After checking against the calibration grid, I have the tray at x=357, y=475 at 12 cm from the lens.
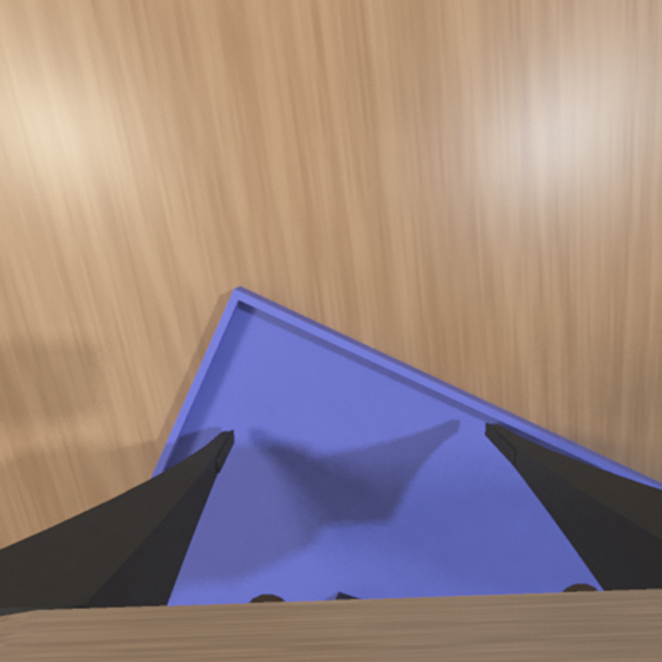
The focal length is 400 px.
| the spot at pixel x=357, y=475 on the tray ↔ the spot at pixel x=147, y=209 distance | 9.5 cm. |
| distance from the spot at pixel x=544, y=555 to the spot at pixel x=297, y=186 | 13.7 cm. |
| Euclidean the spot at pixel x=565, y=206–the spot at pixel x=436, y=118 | 4.3 cm. |
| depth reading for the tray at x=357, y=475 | 12 cm. |
